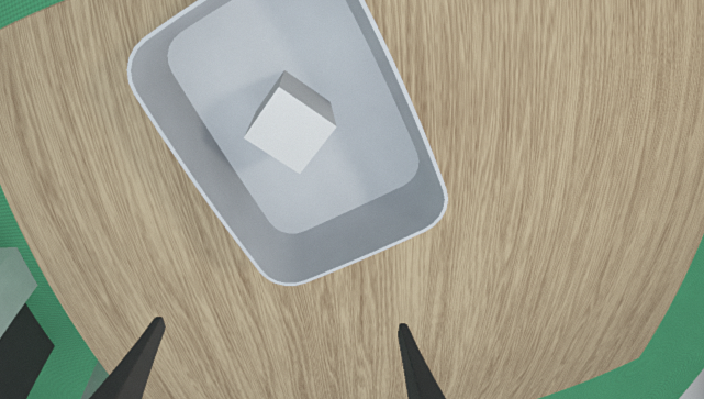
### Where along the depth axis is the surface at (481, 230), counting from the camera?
About 42.7 centimetres

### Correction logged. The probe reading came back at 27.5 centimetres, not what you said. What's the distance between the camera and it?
27.5 centimetres

